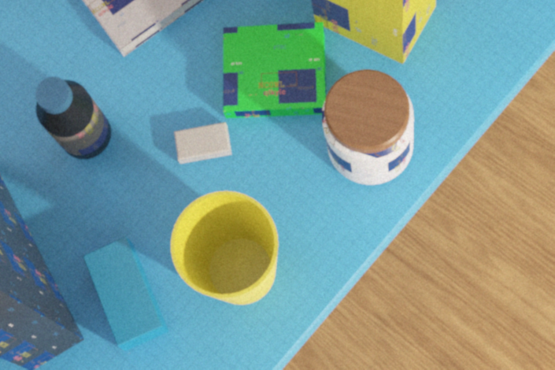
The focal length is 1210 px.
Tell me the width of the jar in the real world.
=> Maybe 0.074 meters.
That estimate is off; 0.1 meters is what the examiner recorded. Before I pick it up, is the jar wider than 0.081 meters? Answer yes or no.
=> yes
